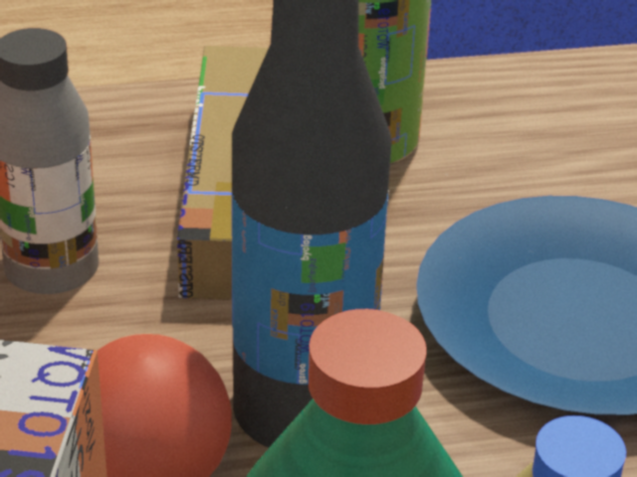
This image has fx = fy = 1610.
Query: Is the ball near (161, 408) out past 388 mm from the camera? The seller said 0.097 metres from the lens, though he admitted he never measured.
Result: Yes
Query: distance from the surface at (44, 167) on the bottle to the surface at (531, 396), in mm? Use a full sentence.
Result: Taking depth into account, the surface at (44, 167) on the bottle and the surface at (531, 396) are 230 mm apart.
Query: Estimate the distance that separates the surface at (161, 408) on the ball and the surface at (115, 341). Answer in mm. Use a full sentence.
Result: Taking depth into account, the surface at (161, 408) on the ball and the surface at (115, 341) are 41 mm apart.
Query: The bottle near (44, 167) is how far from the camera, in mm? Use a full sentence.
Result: Along the camera's viewing axis, the bottle near (44, 167) is 697 mm out.
